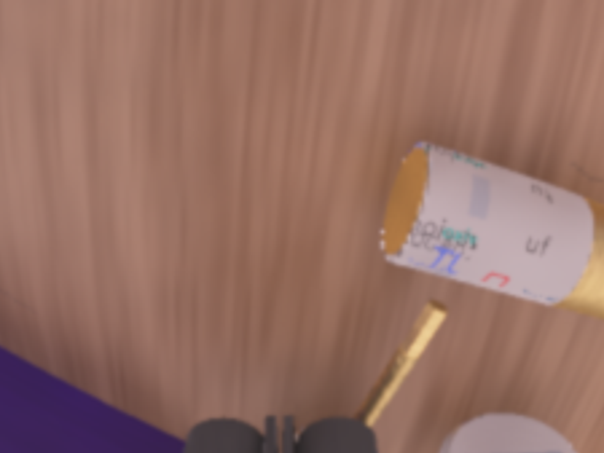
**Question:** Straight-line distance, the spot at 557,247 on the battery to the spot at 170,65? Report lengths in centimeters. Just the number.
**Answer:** 6.3

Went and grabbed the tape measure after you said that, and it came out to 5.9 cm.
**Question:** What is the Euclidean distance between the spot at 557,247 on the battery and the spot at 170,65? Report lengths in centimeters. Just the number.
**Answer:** 5.9

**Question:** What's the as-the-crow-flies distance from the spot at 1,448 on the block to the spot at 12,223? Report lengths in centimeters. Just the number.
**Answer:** 3.8

